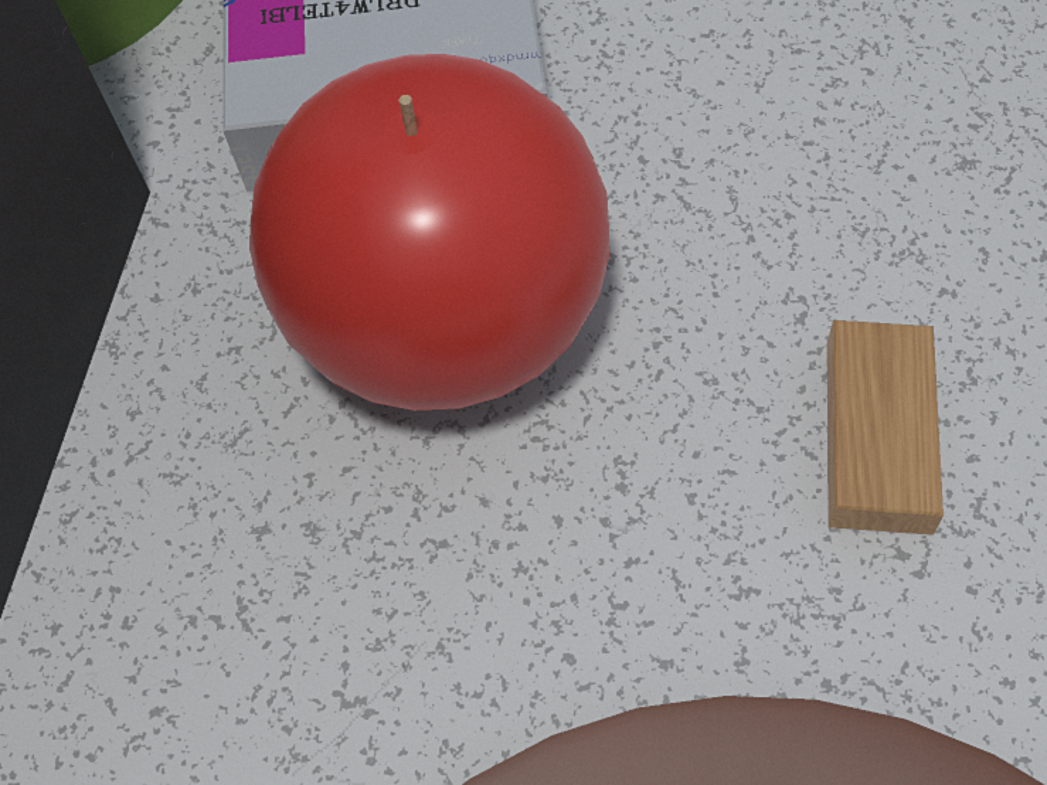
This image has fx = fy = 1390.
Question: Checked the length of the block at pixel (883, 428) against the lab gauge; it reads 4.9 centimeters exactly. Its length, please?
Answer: The longest visible dimension of the block at pixel (883, 428) is 4.9 centimeters.

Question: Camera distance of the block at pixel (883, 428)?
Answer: The range from the camera to the block at pixel (883, 428) is 31.4 centimeters.

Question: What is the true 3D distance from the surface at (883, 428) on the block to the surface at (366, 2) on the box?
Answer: Measured in 3D, the distance from the surface at (883, 428) on the block to the surface at (366, 2) on the box is 17.1 centimeters.

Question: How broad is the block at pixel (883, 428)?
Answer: The width across the block at pixel (883, 428) works out to 2.5 centimeters.

